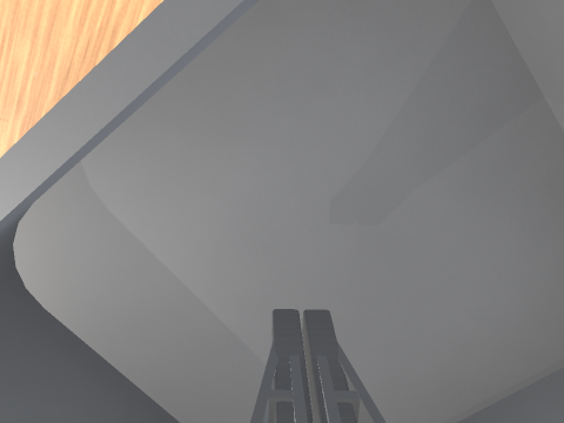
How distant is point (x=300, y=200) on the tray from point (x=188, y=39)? about 6.5 centimetres
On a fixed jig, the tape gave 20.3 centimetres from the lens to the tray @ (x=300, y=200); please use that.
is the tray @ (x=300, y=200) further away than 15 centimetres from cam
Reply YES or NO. YES
